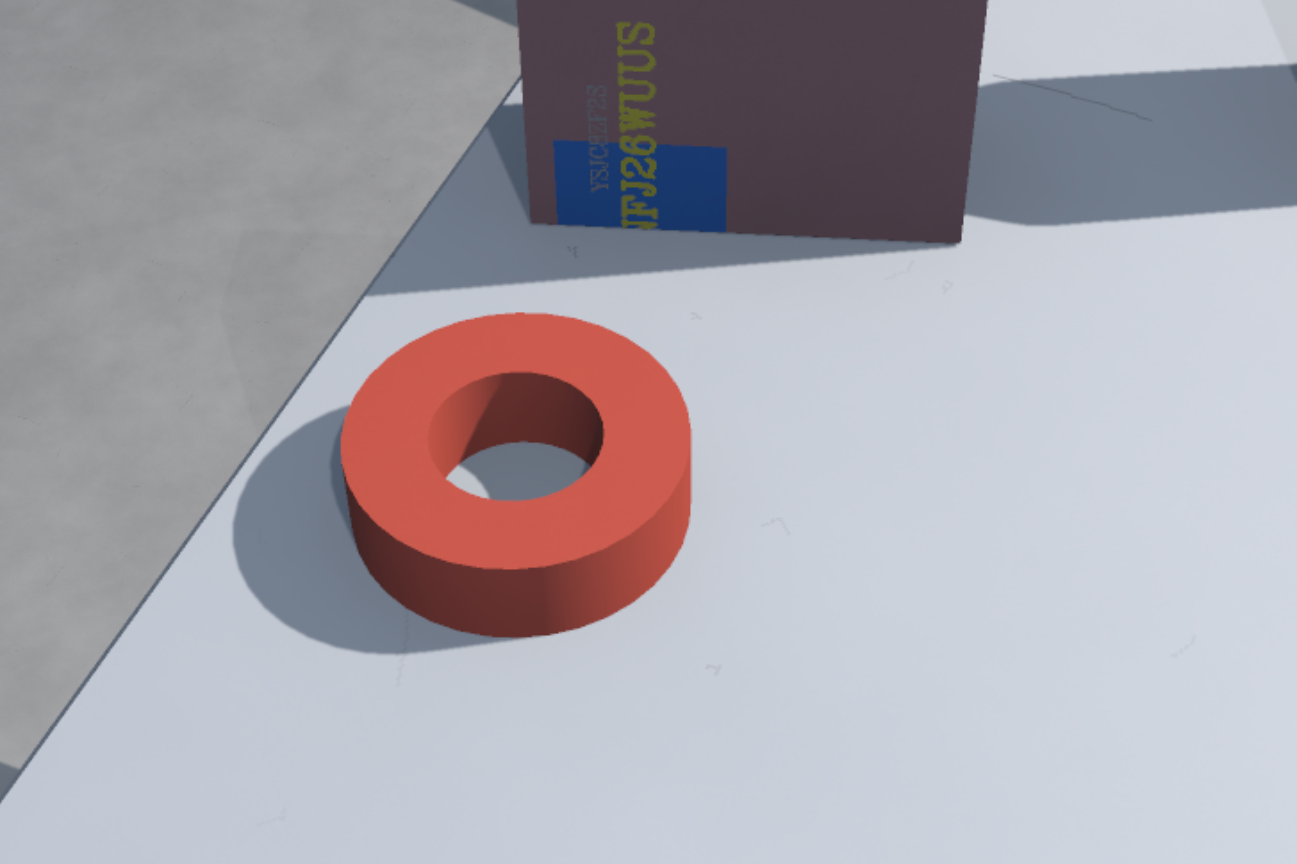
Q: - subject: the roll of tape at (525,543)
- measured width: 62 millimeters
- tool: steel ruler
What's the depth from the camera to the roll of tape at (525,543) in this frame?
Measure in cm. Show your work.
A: Actual span = 6.2 cm, as given
Edges: (343, 474), (689, 474)
Apparent span = 689 - 343 = 346 px
Focal length ≈ 2480 px
Distance = focal length * actual span / apparent span = 2480 * 6.2 / 346 = 44.4 cm
